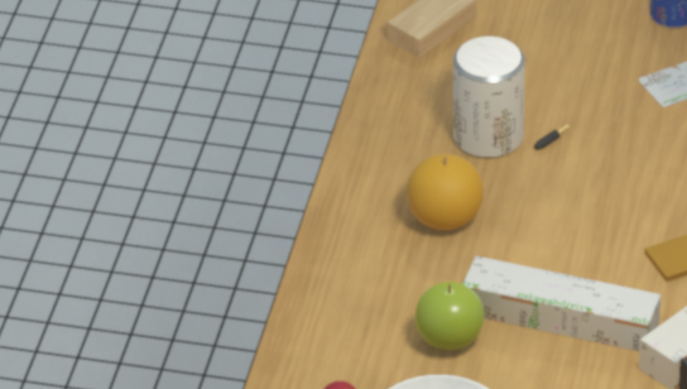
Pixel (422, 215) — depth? 13 feet or so.
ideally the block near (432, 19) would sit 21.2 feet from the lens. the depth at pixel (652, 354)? The camera is 12.4 feet from pixel (652, 354).
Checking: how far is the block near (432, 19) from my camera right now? It's roughly 13.8 feet from the lens.
